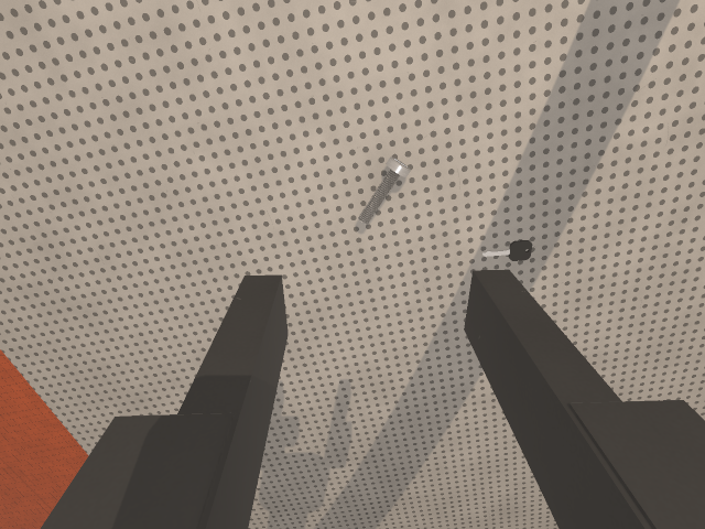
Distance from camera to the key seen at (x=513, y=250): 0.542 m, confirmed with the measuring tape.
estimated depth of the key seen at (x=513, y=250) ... 0.542 m
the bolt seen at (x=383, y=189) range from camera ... 0.481 m
